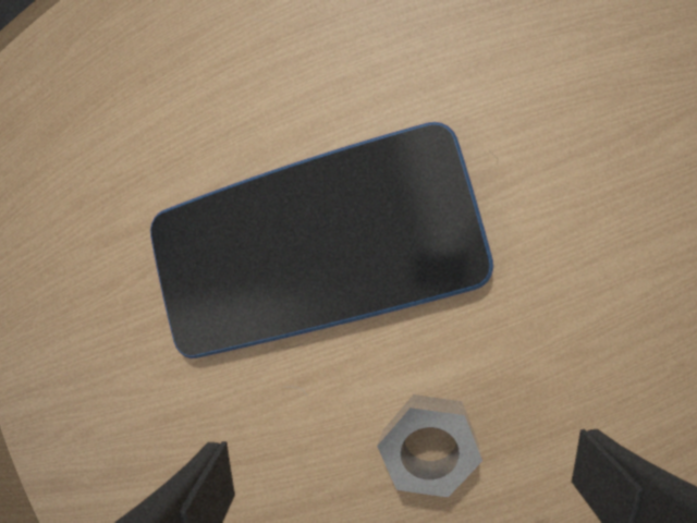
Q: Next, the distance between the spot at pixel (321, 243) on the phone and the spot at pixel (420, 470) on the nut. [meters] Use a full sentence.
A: The vector from the spot at pixel (321, 243) on the phone to the spot at pixel (420, 470) on the nut has a length of 0.108 metres.
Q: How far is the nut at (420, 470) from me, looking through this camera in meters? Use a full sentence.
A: Seen from the camera, the nut at (420, 470) lies at a depth of 0.181 metres.
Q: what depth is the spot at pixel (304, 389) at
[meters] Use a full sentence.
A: In camera coordinates, the spot at pixel (304, 389) has a depth of 0.204 metres.
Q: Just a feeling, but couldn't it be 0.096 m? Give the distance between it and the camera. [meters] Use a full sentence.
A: The spot at pixel (304, 389) has a depth from the camera of 0.204 metres.
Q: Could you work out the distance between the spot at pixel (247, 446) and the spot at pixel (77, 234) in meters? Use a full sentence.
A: As the crow flies, the spot at pixel (247, 446) to the spot at pixel (77, 234) is 0.155 metres.
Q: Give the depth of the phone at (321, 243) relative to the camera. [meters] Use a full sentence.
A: Measured from the camera, the phone at (321, 243) is 0.195 metres away.
